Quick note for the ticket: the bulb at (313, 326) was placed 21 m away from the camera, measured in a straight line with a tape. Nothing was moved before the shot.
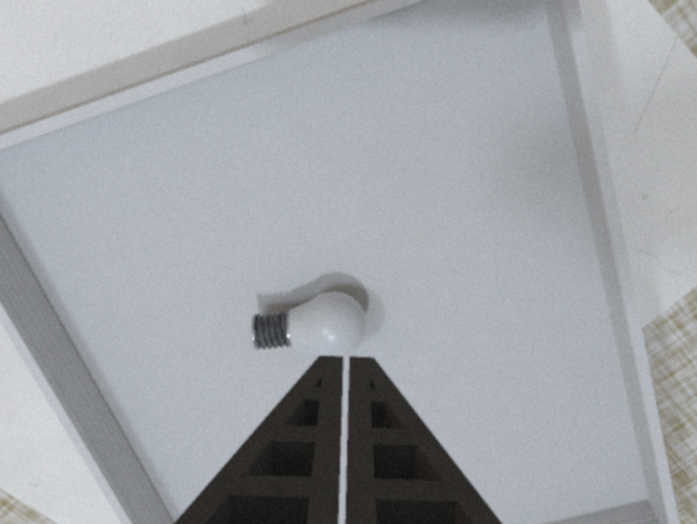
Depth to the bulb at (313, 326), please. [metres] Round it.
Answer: I think there's been a mix-up: it looks like 0.24 m, not 21 m.
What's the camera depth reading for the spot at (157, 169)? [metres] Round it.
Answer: It's 0.24 m away.
